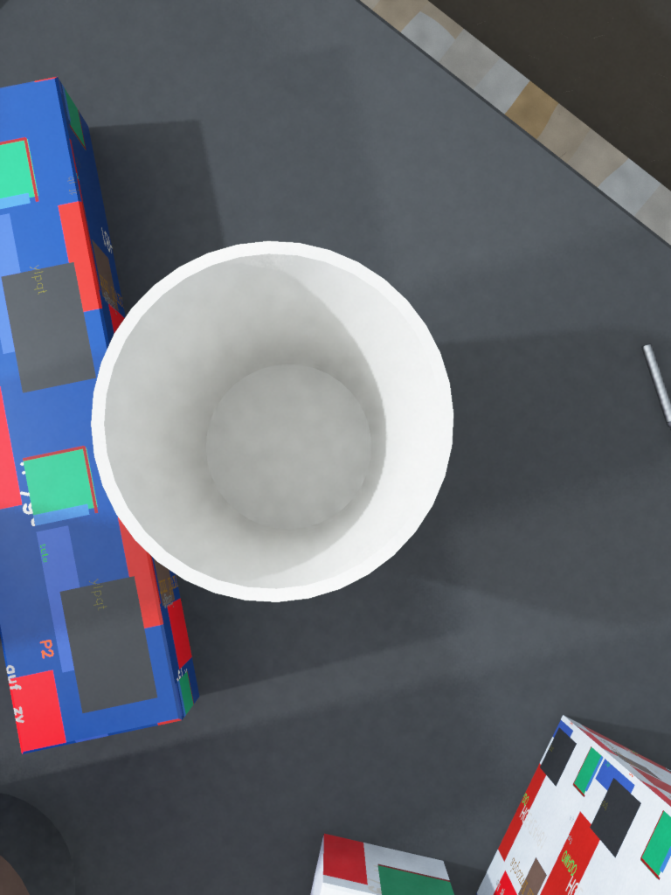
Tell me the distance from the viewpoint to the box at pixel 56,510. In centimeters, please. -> 28.3 cm
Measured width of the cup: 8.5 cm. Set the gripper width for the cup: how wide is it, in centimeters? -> 8.5 cm
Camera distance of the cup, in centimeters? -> 31.9 cm
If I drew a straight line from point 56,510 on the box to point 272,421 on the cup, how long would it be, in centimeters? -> 7.5 cm
